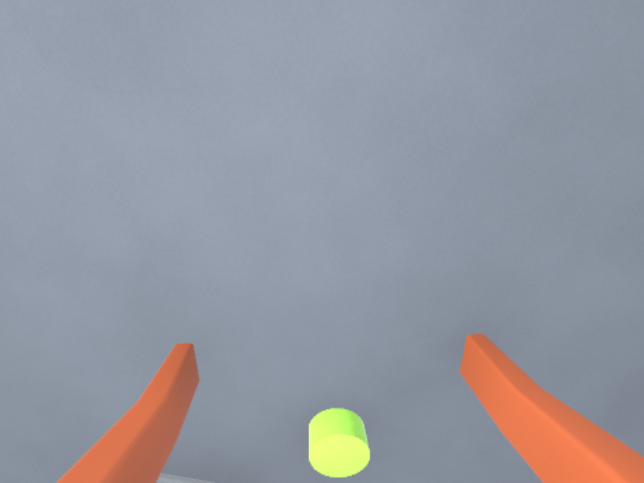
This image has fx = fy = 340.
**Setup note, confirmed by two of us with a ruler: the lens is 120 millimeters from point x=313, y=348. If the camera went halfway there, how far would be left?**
60 millimeters

